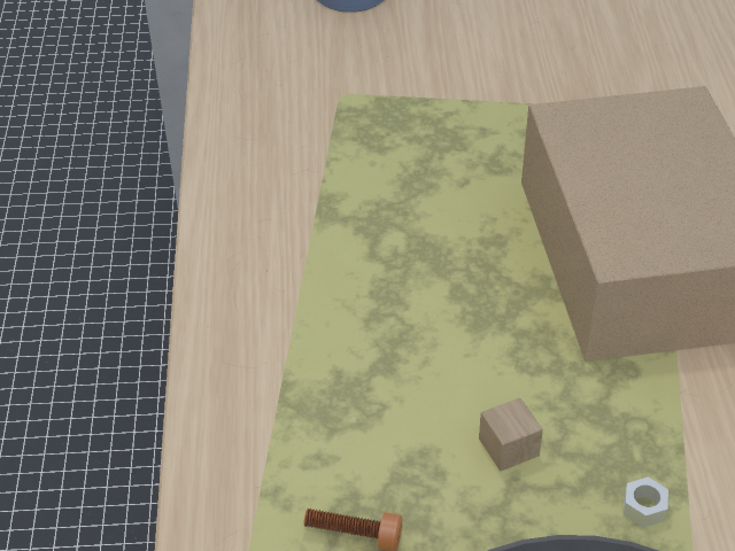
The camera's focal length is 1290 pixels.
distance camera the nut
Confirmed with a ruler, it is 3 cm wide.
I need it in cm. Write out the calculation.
Physical size = 3.0 cm (as stated)
Edges: (623, 500), (667, 503)
Size in pixels = √((667 − 623)² + (503 − 500)²) = 44 px
Distance from the camera = focal length × physical size / size in pixels = 1290 × 3.0 / 44 = 88.0 cm
